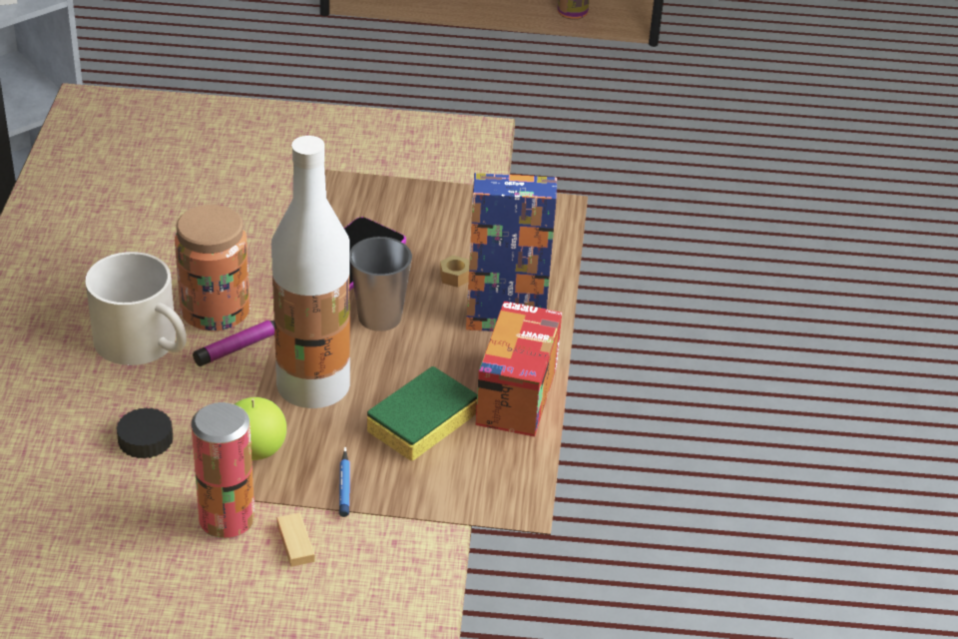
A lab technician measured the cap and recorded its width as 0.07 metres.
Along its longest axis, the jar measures 0.17 metres.
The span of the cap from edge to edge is 0.07 metres.
